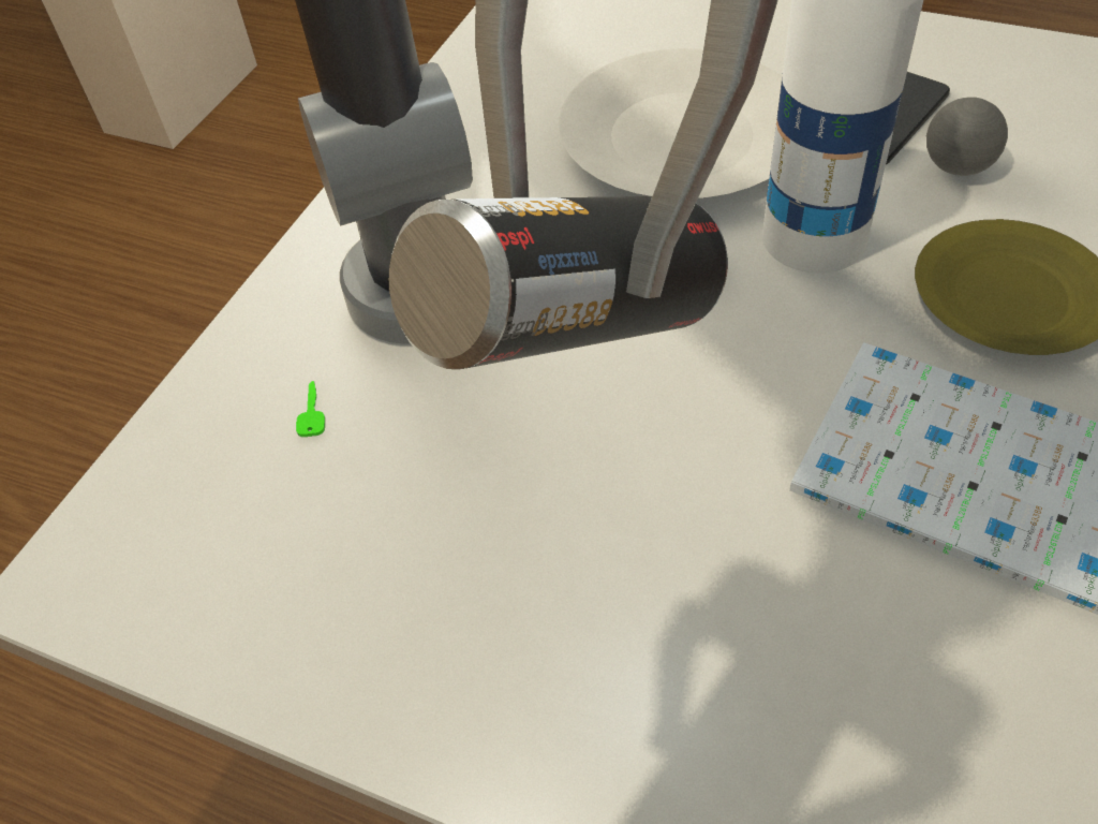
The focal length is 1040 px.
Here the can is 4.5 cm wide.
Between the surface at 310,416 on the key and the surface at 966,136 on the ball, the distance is 52.8 cm.
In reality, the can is 4.5 cm wide.
